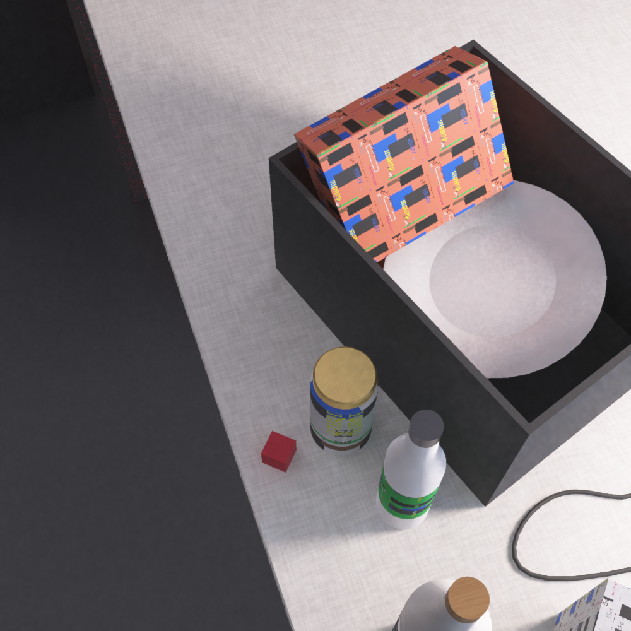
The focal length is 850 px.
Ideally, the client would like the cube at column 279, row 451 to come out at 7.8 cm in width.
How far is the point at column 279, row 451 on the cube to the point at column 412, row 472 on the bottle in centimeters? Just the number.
19.9
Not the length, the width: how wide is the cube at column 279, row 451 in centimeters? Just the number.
3.4
